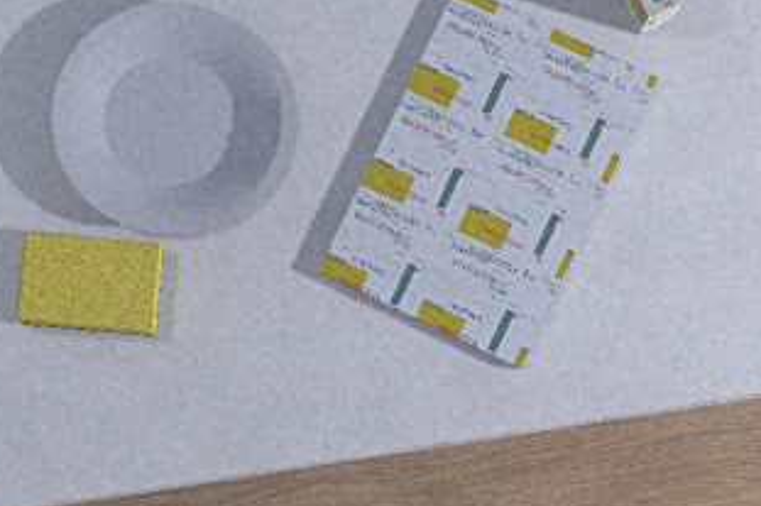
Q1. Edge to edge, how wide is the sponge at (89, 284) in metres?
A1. About 0.07 m.

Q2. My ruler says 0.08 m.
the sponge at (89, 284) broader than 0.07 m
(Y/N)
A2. Y.

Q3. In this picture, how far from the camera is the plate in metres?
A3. About 3.02 m.

